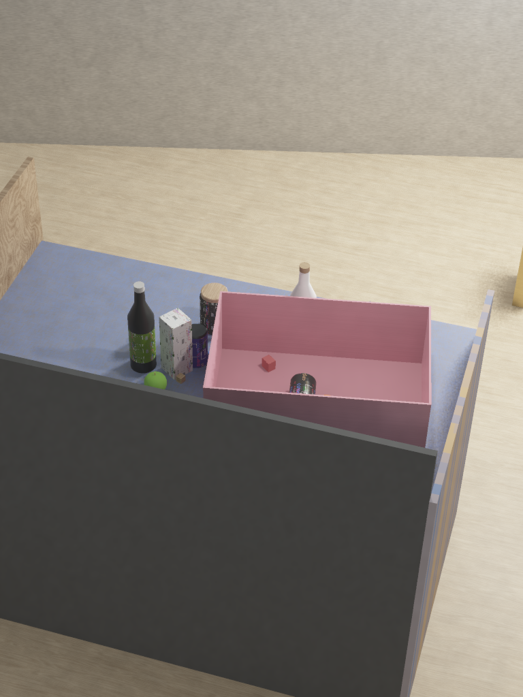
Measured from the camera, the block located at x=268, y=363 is 12.8 feet away.
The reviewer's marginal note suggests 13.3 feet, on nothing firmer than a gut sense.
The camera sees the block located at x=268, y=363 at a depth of 12.8 feet.
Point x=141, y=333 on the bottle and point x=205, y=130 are 8.5 feet apart.
